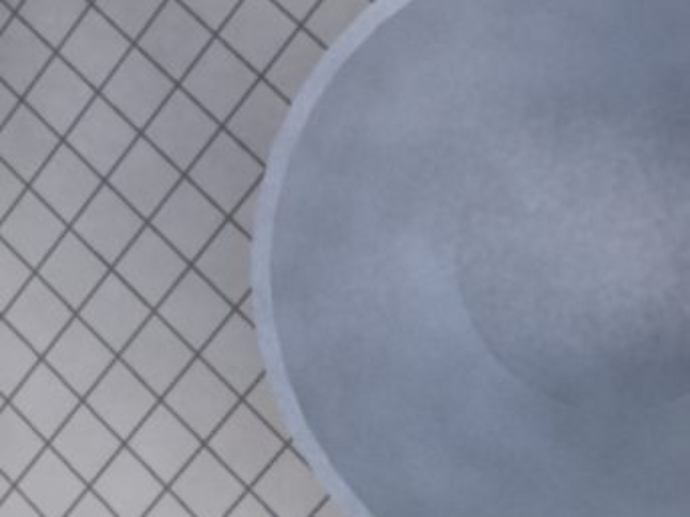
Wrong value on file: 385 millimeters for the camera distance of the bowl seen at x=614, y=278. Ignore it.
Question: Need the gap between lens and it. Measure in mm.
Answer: 161 millimeters

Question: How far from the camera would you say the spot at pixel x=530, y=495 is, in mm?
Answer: 158 millimeters

